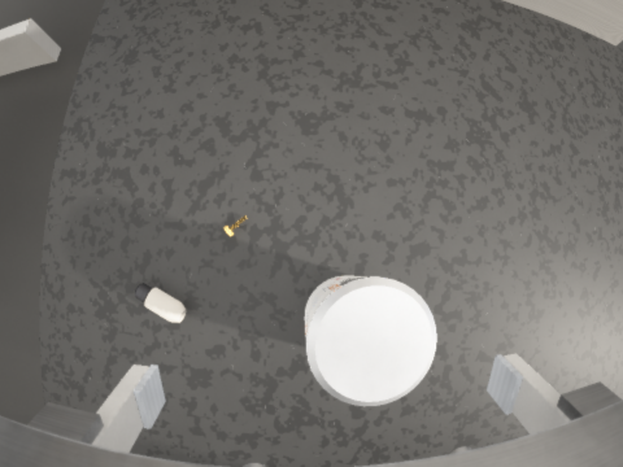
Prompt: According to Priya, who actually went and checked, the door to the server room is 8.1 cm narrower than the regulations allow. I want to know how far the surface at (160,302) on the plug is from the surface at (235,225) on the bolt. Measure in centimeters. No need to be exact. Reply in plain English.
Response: Looks like 9 cm.

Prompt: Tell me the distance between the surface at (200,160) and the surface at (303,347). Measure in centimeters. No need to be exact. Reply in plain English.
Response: Approximately 18 cm.

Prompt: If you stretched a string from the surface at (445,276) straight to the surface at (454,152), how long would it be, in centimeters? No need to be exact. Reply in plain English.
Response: I get 11 cm.

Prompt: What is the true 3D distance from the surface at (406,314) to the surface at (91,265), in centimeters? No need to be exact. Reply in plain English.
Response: Around 28 cm, point to point.

